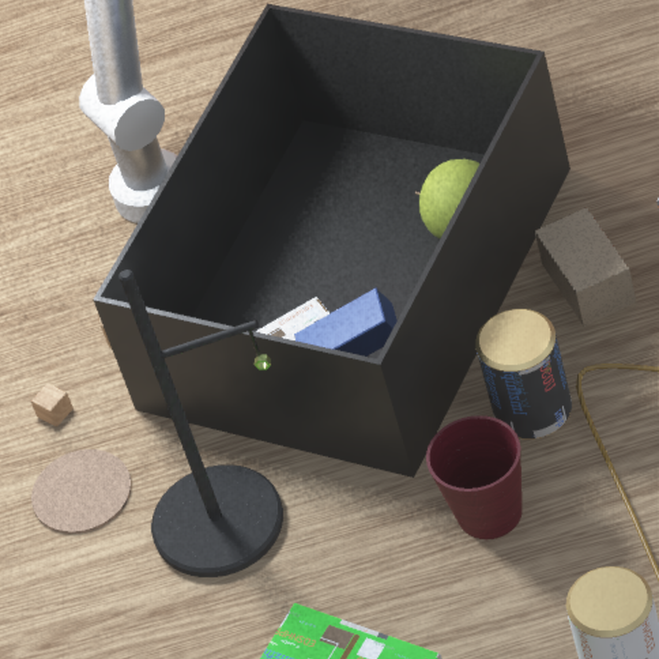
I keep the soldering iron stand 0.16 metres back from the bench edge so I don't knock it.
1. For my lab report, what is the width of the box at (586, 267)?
0.06 metres
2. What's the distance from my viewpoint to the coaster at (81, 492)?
3.31 metres
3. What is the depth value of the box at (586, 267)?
3.27 metres
